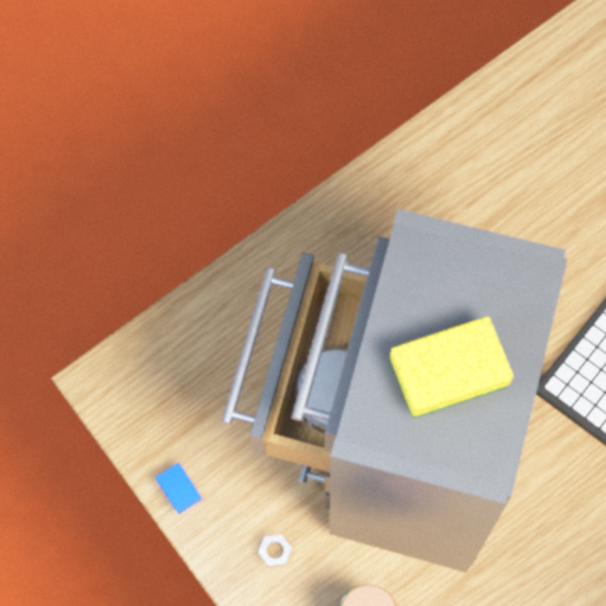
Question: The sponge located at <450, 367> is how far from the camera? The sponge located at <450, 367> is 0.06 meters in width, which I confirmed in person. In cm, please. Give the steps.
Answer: Real size ≈ 6.0 cm (your figure)
Endpoints: (440, 333), (462, 401)
Apparent size = √((462 − 440)² + (401 − 333)²) = 71 px
Focal length ≈ 1620 px
Depth = focal length × real size / apparent size = 1620 × 6.0 / 71 = 136.9 cm
